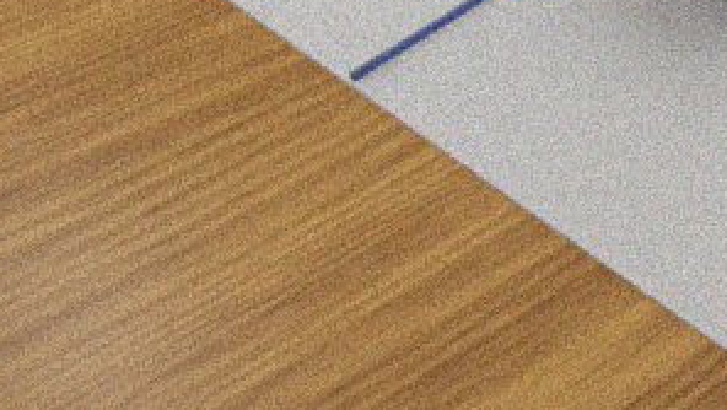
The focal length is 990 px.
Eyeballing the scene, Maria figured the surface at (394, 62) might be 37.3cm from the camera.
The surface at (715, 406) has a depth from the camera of 24.6cm.
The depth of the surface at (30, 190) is 36.1cm.
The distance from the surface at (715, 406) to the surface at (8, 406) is 19.5cm.
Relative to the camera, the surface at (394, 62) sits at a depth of 37.2cm.
